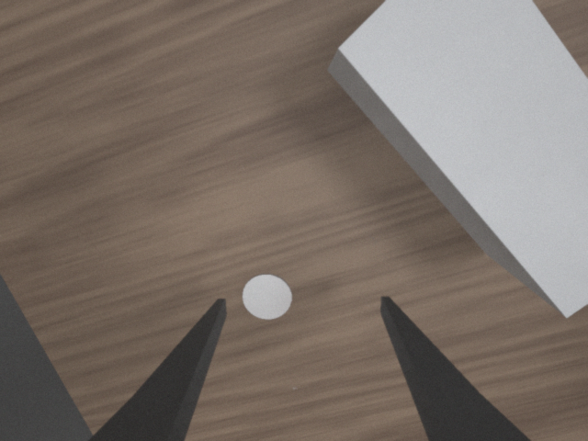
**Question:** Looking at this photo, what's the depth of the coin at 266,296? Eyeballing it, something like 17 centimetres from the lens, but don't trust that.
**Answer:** 18.8 centimetres

